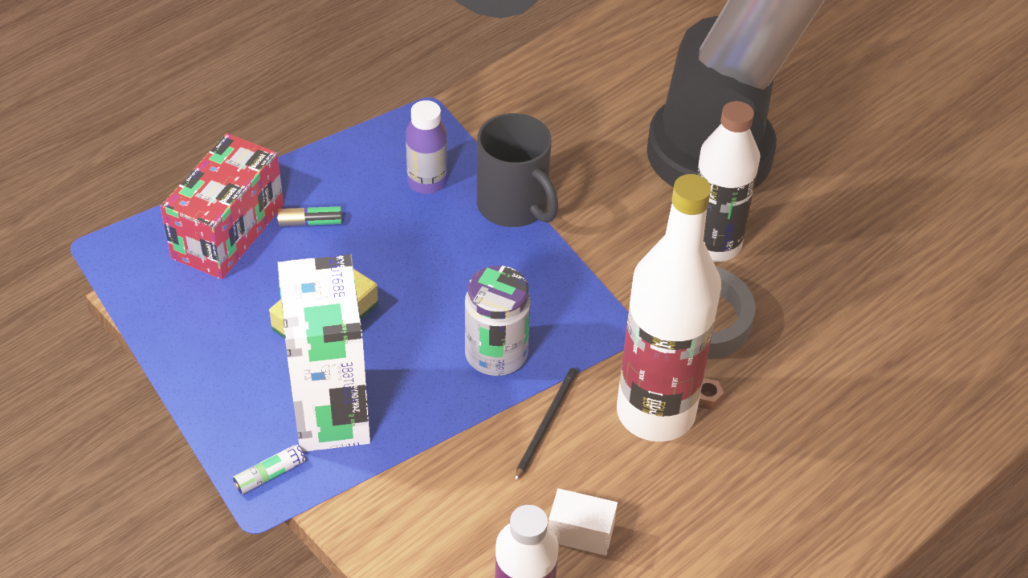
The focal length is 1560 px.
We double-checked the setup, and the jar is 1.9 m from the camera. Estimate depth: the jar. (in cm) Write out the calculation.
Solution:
Distance ≈ 190.0 cm (as stated)
Answer: 190.0 cm
